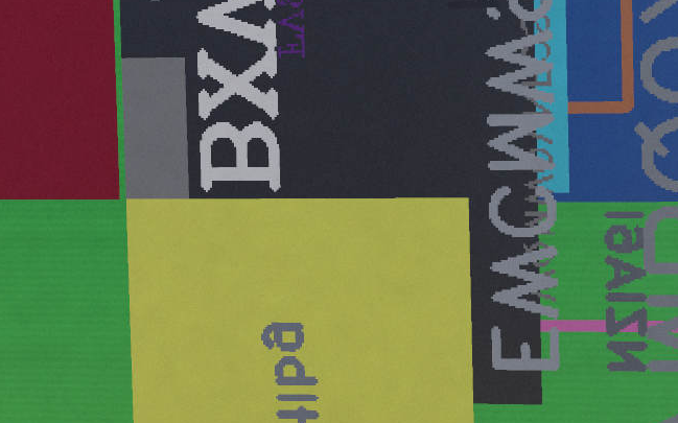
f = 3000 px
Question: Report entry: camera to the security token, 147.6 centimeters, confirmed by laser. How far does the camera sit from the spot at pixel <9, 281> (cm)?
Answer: 25.6

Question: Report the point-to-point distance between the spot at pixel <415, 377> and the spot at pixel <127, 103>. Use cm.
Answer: 3.3

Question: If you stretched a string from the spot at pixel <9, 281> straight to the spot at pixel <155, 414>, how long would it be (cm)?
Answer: 1.7

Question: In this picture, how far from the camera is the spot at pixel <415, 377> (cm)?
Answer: 24.5

